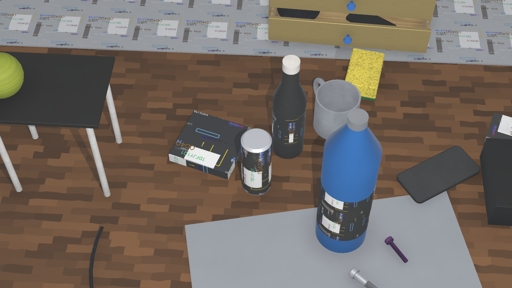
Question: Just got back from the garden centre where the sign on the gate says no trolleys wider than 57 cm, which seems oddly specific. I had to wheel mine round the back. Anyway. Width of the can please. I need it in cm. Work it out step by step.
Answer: Distance from the camera ≈ 134.2 cm
Endpoints: (241, 161), (271, 161)
Span in the image = 271 - 241 = 30 px
Focal length ≈ 780 px
Real span = distance from the camera * span in the image / focal length = 134.2 * 30 / 780 = 5.2 cm
